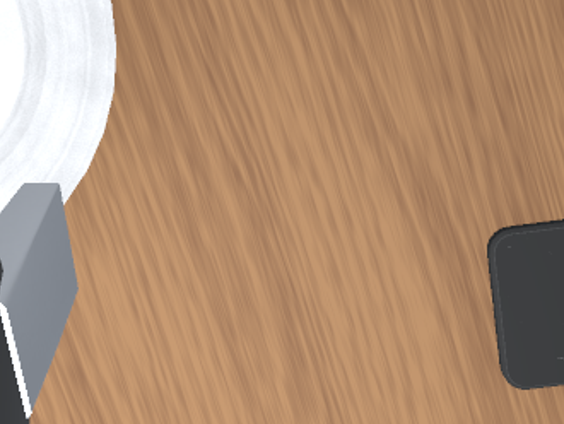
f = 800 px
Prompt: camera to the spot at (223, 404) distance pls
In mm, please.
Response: 352 millimeters.

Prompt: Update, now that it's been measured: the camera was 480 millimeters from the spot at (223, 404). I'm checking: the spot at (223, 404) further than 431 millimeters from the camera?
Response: Yes

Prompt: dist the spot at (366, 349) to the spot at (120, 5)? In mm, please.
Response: It comes to 239 millimeters.

